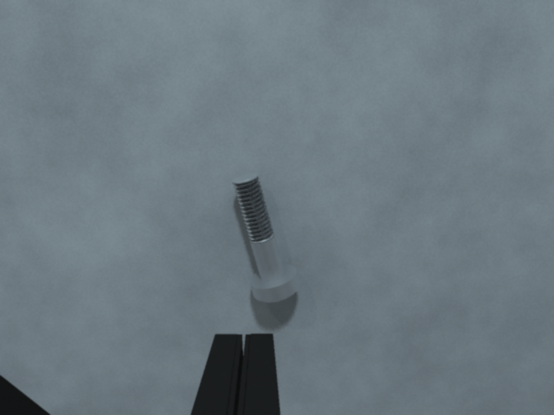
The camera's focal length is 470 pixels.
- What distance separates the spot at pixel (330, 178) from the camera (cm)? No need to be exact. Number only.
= 22
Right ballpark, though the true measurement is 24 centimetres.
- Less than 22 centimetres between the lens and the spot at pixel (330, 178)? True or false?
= False.
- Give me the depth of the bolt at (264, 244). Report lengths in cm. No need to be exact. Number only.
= 23
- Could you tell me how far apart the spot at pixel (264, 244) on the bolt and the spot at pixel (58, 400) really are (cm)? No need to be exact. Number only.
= 17
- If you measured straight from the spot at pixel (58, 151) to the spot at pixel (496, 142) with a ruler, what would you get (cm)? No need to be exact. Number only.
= 22
